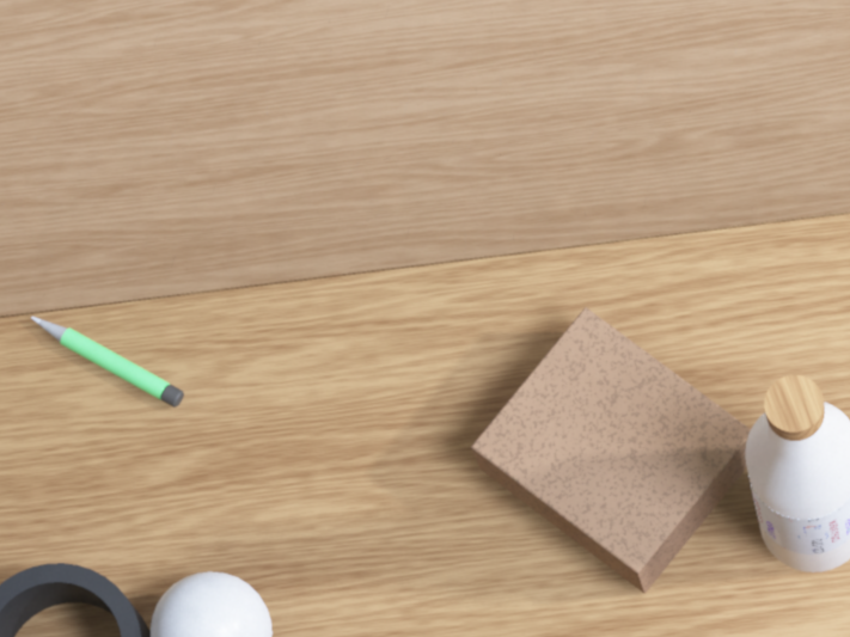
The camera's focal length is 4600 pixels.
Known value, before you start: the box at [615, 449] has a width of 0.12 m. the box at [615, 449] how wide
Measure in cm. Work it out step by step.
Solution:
Actual size ≈ 12.0 cm (from the question)
There's nothing to calculate: the width is 12.0 cm.
